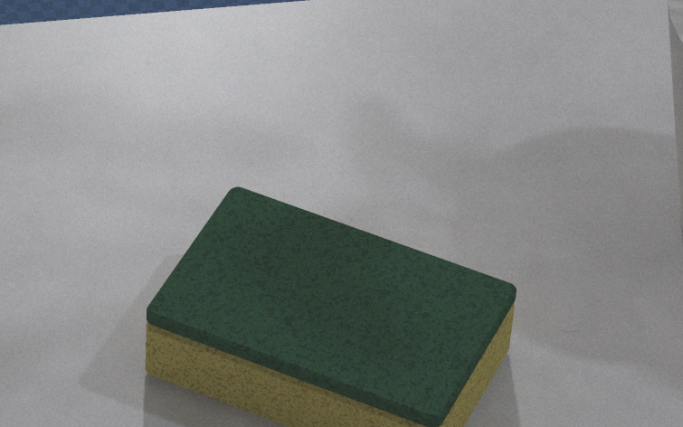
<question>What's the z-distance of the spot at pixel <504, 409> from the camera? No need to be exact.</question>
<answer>46 inches</answer>
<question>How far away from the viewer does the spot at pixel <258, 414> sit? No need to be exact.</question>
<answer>46 inches</answer>
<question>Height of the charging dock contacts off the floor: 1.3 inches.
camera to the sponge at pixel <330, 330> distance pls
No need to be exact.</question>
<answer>45 inches</answer>
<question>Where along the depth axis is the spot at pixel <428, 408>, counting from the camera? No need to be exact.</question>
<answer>44 inches</answer>
